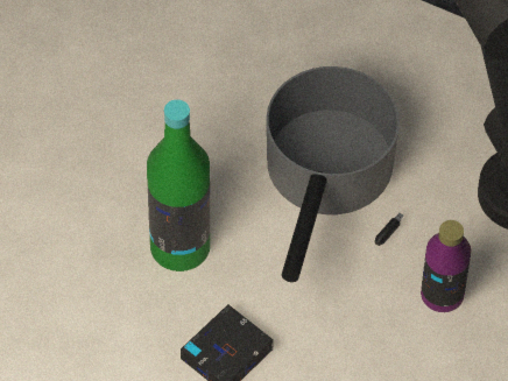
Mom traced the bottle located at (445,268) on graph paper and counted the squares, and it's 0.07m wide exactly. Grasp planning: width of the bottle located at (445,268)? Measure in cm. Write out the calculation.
Actual size = 7.0 cm (given)
No estimate is needed, so the answer is 7.0 cm.
